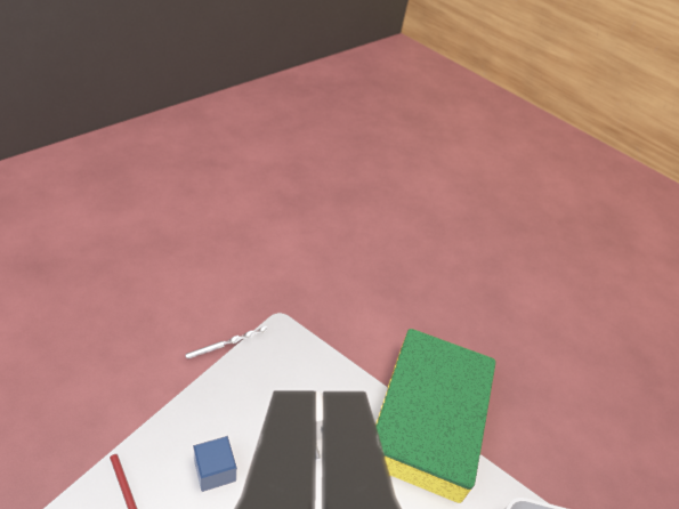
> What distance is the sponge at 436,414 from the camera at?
0.423 m
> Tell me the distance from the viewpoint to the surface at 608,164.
0.767 m
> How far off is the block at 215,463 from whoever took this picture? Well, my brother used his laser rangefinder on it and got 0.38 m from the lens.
0.38 m
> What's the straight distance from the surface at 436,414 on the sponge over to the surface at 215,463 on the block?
0.163 m
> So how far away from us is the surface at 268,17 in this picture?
0.75 m
